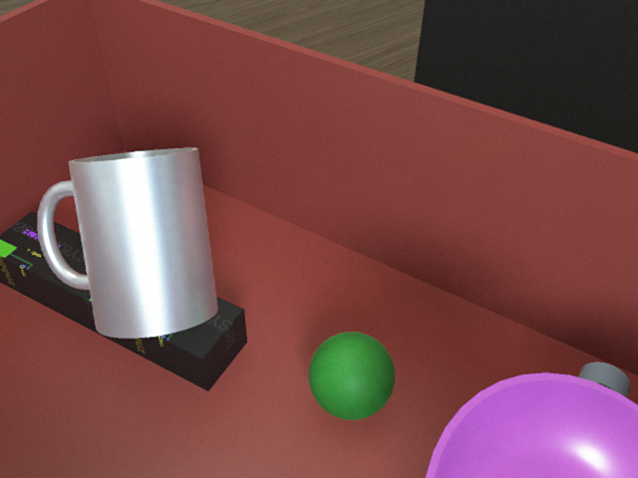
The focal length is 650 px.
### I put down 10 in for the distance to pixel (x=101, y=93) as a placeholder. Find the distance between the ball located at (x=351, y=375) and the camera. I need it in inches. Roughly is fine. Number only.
16

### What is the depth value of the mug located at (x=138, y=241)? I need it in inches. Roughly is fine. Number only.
14

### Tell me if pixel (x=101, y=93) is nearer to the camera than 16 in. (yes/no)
no

